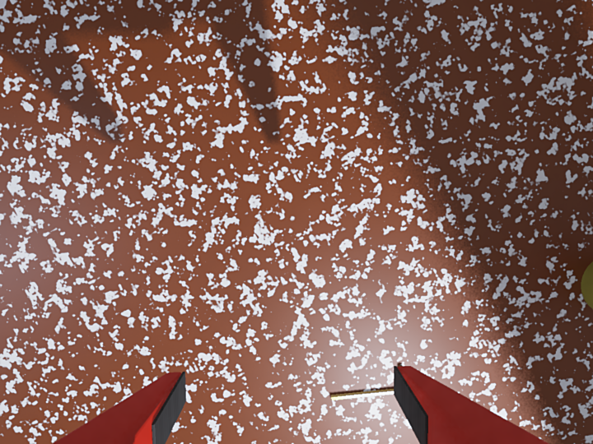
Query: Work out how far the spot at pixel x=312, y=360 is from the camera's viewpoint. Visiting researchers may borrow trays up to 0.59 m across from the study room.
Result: 0.254 m
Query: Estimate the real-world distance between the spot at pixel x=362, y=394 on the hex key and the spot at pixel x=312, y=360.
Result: 0.042 m
